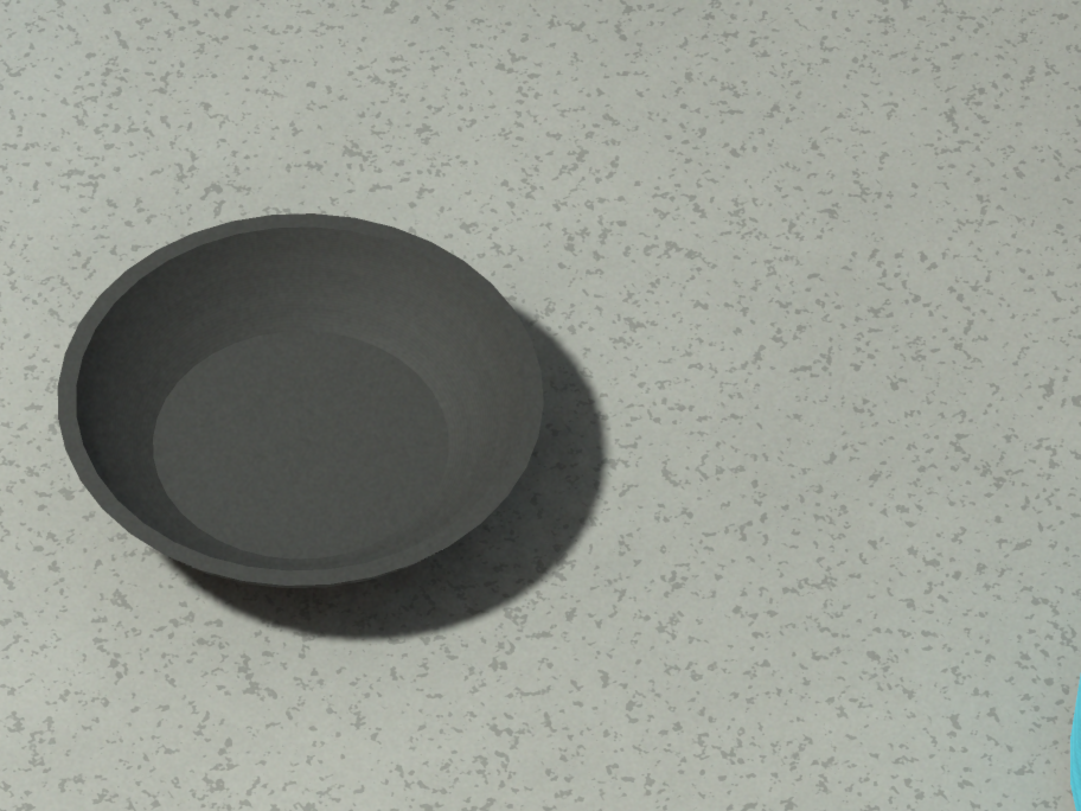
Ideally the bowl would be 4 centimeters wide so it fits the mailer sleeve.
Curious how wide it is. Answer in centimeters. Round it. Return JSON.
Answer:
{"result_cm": 8}
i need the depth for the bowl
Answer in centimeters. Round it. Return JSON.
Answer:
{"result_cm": 95}
